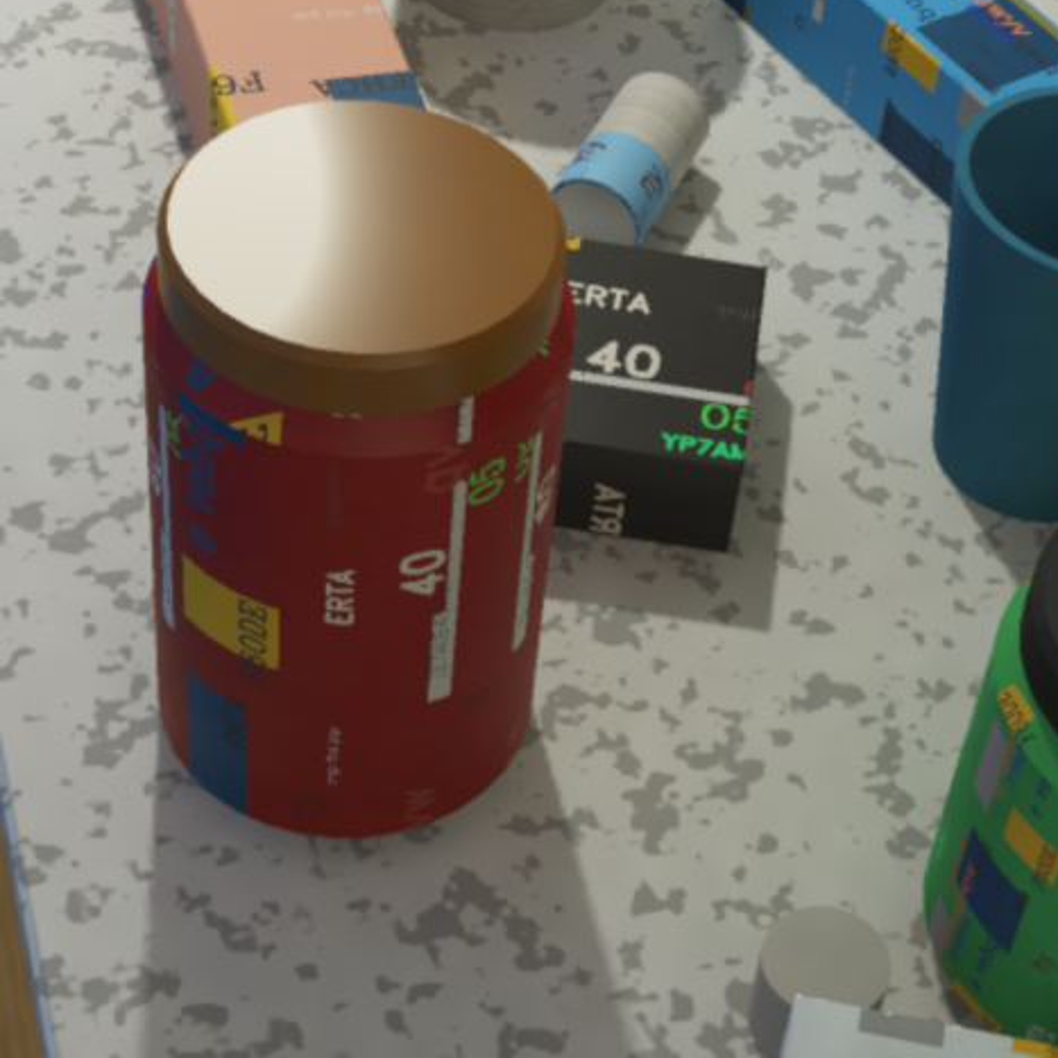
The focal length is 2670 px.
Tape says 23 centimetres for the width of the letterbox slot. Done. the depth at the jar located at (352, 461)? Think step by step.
True size ≈ 7.6 cm
Endpoints: (148, 468), (558, 468)
Size in the image = 558 − 148 = 410 px
Distance = focal length × true size ÷ size in the image = 2670 × 7.6 ÷ 410 = 49.5 cm
